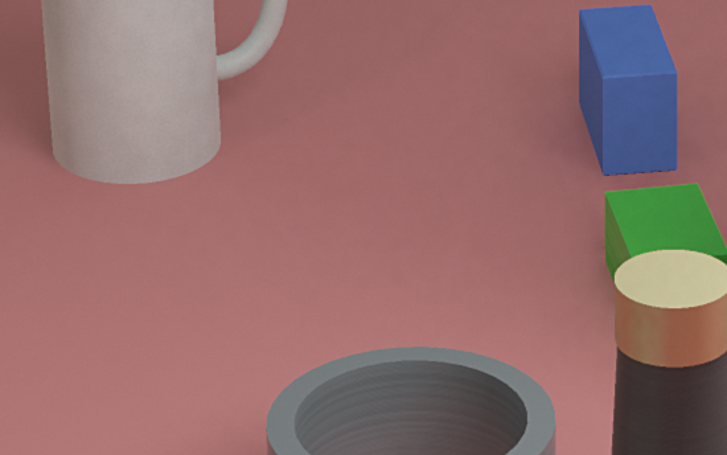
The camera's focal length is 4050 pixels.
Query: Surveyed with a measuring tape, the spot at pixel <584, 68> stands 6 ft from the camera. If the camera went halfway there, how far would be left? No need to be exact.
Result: 3 ft.
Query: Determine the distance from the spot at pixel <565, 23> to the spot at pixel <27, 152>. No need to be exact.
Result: 1 ft.
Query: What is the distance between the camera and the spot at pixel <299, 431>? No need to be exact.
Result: 5 ft.
